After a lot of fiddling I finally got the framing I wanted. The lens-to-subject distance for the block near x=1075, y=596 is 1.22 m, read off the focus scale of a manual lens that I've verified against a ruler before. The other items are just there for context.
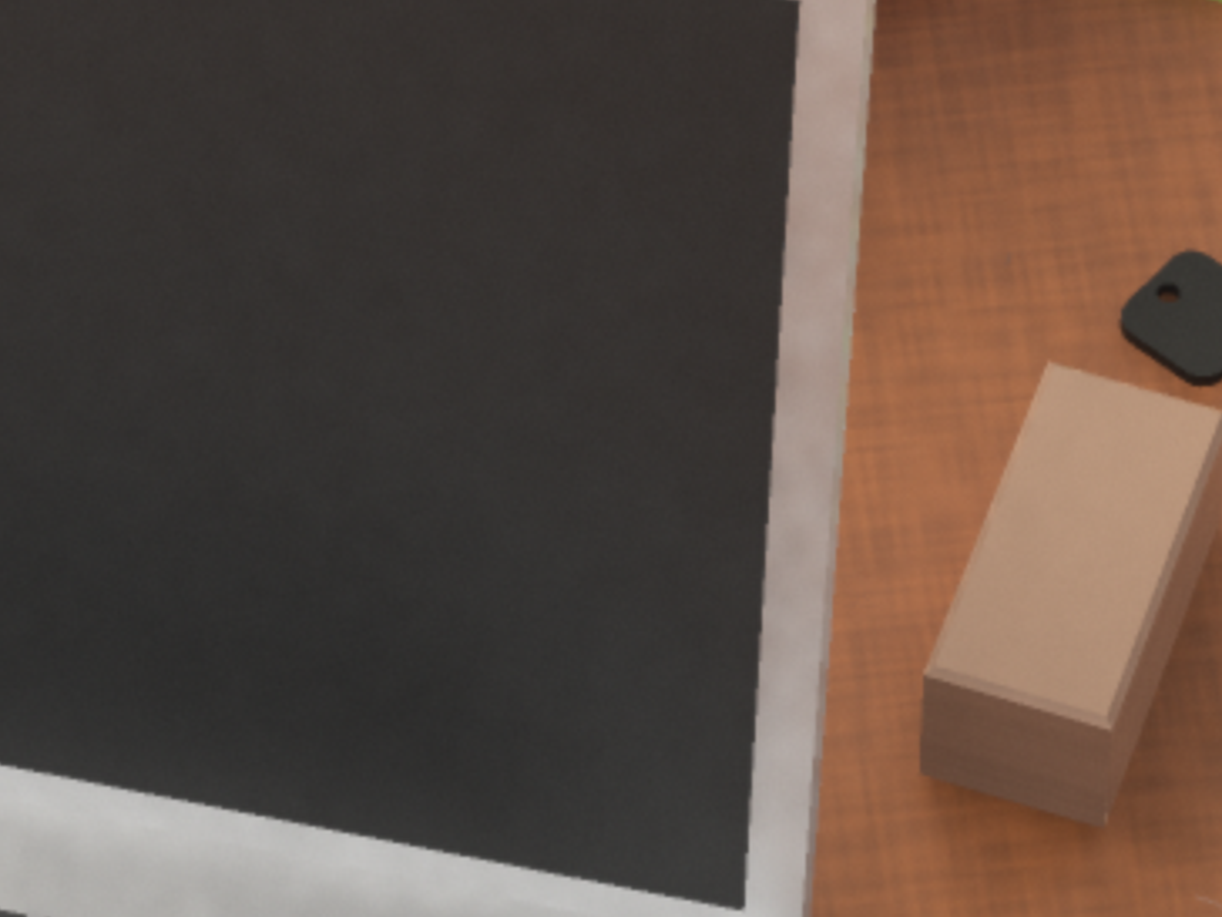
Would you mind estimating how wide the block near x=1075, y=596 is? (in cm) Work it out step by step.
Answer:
Depth ≈ 122.0 cm, as given
Edge pixels: (972, 555), (1176, 632)
Size in the image = √((1176 - 972)² + (632 - 555)²) = 218 px
Focal length ≈ 7800 px
Real size = depth · size in the image / focal length = 122.0 · 218 / 7800 = 3.4 cm
